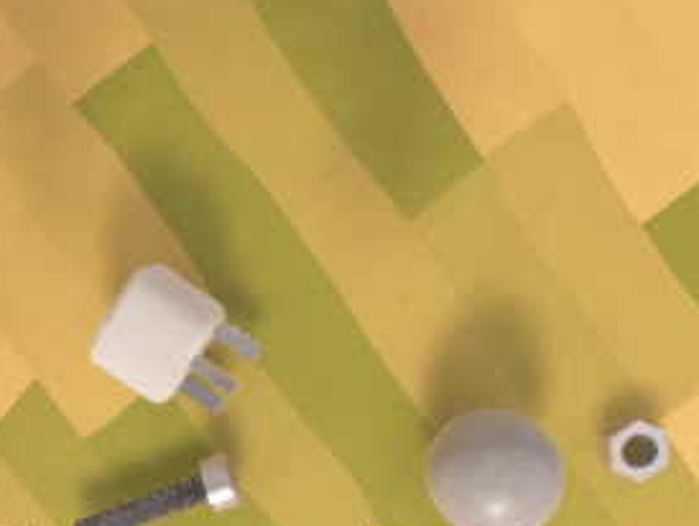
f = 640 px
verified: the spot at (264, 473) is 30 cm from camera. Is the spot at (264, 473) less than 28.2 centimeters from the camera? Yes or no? No.
